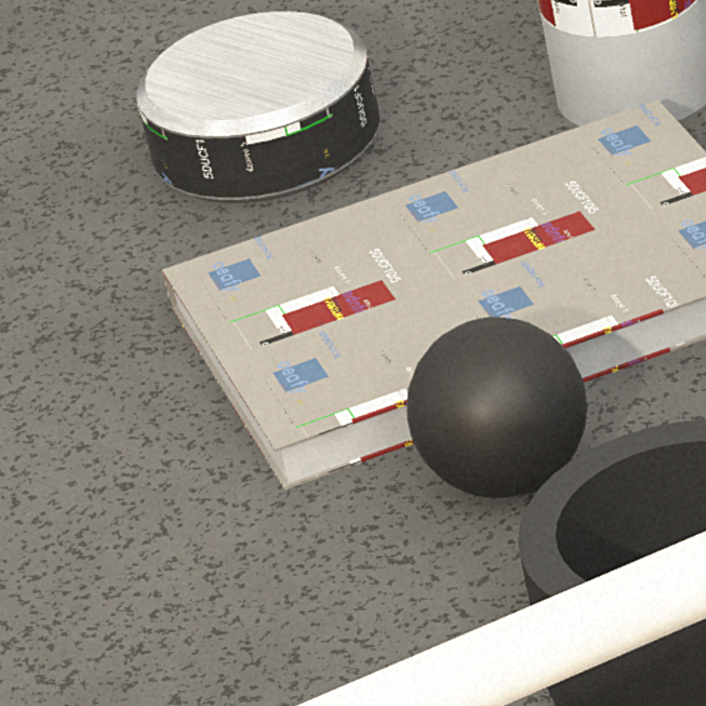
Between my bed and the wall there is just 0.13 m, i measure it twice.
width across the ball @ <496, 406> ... 0.06 m.
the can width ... 0.08 m.
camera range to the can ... 1.47 m.
